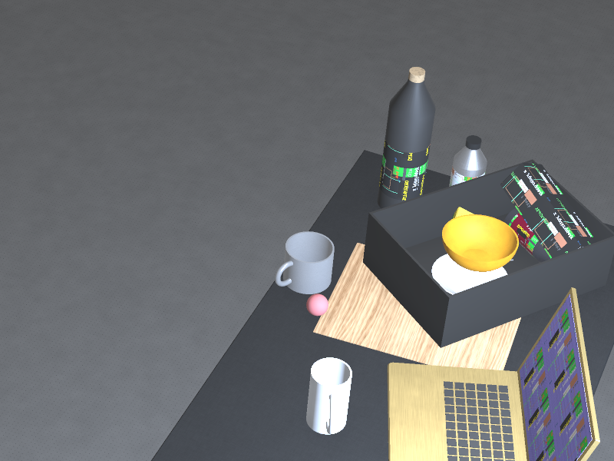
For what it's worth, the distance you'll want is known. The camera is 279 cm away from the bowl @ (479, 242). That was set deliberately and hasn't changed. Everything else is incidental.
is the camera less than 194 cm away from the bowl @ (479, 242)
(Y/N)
N.
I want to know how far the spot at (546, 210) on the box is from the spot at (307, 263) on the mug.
Around 46 cm.
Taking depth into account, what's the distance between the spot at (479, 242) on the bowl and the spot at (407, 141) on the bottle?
Around 24 cm.
